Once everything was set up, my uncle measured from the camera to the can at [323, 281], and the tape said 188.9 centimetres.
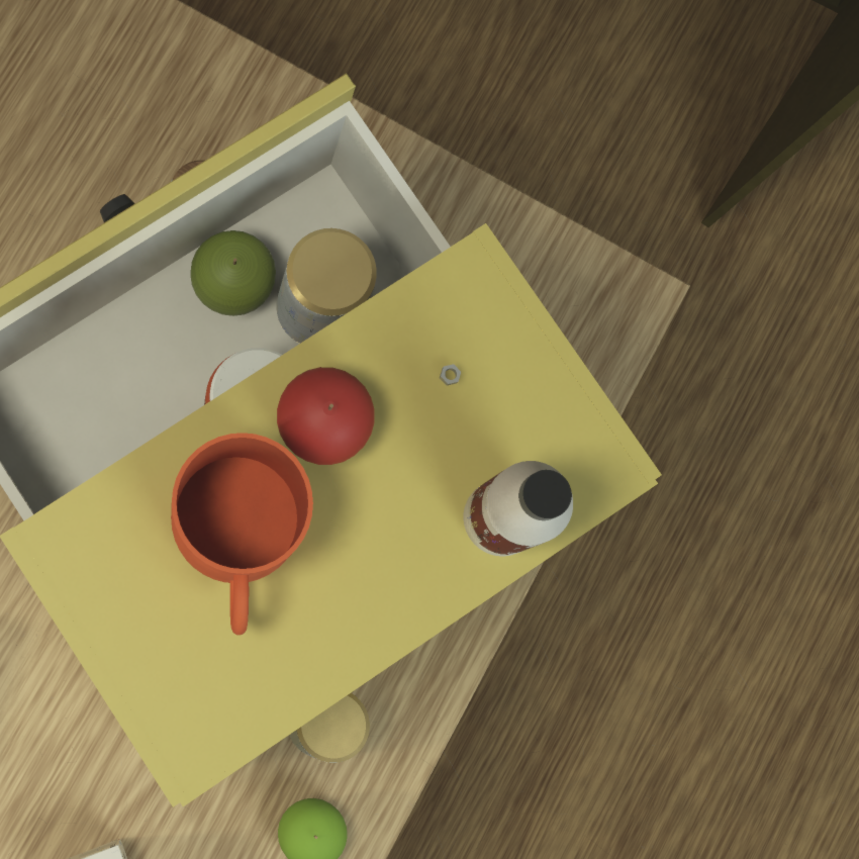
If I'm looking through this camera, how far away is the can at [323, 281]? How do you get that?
Distance from the camera = 188.9 cm (given)
Answer: 188.9 cm
